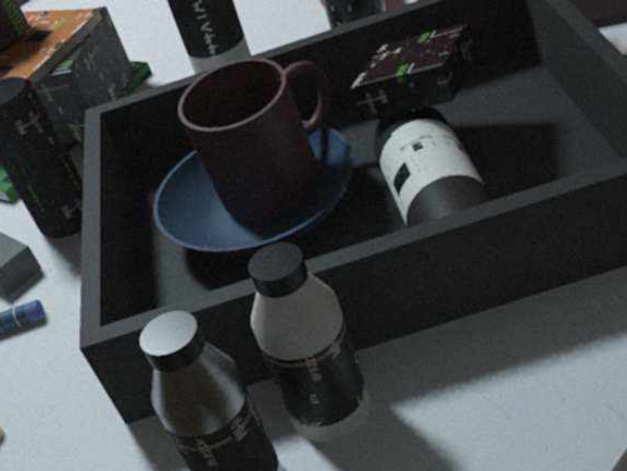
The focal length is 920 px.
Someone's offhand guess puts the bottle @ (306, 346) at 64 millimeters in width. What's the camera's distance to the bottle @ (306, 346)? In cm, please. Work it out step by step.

Real size ≈ 4.9 cm
Opposite edges: (264, 356), (346, 327)
Size in pixels = √((346 − 264)² + (356 − 327)²) = 87 px
Distance = focal length × real size ÷ size in pixels = 920 × 4.9 ÷ 87 = 51.8 cm
